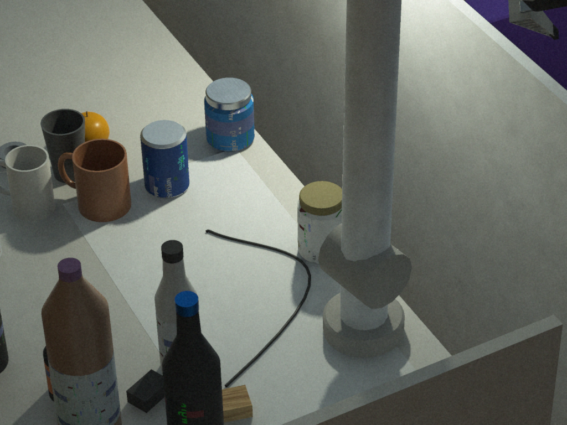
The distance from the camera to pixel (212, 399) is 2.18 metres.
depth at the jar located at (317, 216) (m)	2.54
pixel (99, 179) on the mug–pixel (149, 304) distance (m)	0.23
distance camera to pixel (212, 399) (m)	2.18
